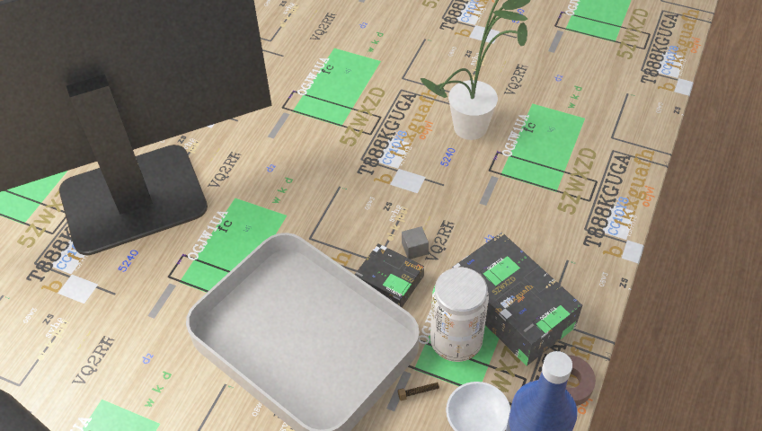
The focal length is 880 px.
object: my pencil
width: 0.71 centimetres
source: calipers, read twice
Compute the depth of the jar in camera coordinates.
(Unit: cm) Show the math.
Real size ~ 7.4 cm
Endpoints: (431, 312), (486, 316)
Size in pixels = sqrt((486 - 431)**2 + (316 - 312)**2) = 55 px
Distance = focal length * real size / size in pixels = 880 * 7.4 / 55 = 118.4 cm
